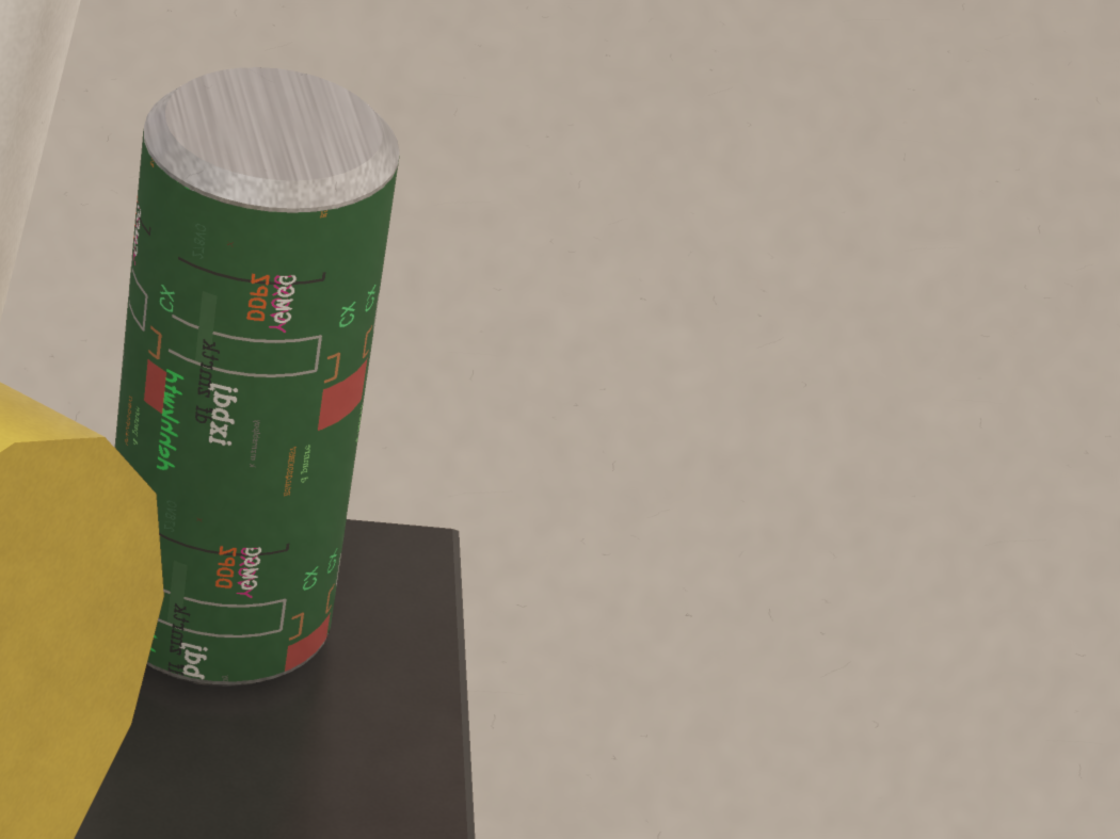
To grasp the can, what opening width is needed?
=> Roughly 2 inches
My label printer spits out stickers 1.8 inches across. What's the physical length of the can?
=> Roughly 5.5 inches
